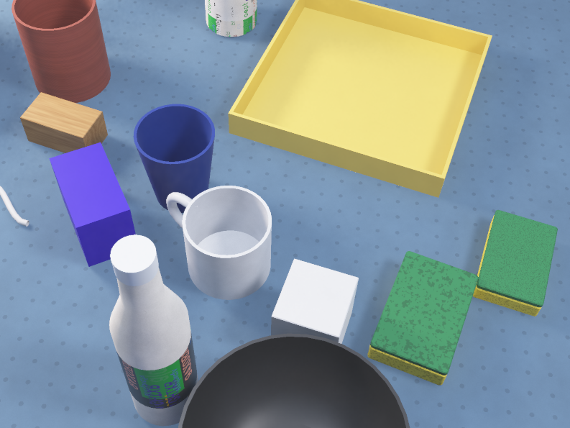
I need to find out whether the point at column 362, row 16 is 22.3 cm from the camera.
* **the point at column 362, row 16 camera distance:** 99.5 cm.
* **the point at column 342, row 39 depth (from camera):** 98.3 cm.
